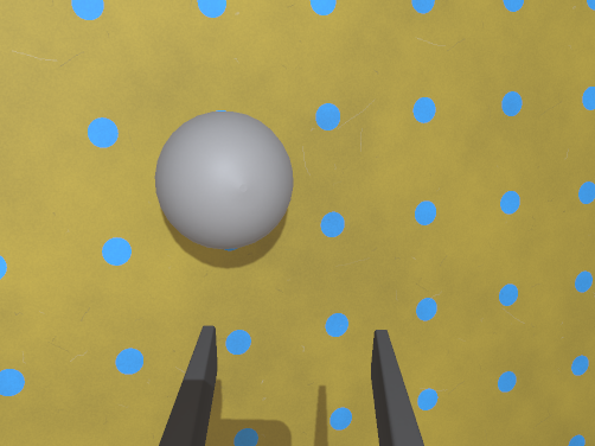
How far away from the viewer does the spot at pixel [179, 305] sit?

27.4 cm

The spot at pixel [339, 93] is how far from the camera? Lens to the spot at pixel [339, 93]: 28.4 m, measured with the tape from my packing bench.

It looks closer to 28.4 cm, so I'd double-check that 28.4 m.

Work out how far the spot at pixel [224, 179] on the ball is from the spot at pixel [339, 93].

8.5 cm

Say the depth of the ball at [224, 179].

22.2 cm

